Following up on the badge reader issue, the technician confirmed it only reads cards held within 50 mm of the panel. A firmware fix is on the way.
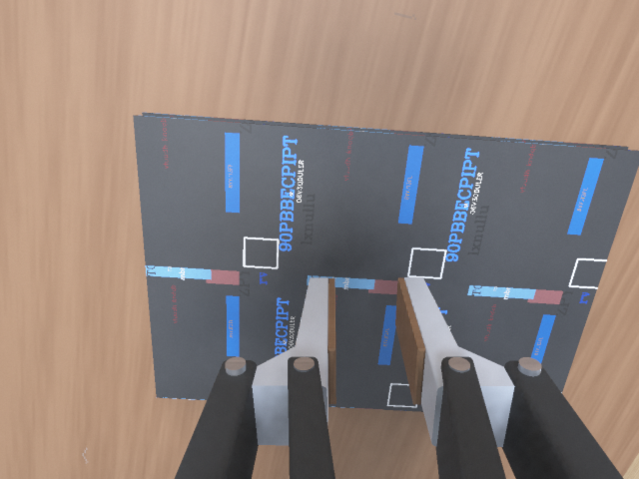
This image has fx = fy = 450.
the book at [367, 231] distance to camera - 165 mm
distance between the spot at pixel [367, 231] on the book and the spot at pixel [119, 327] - 113 mm
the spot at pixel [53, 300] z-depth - 186 mm
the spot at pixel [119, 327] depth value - 191 mm
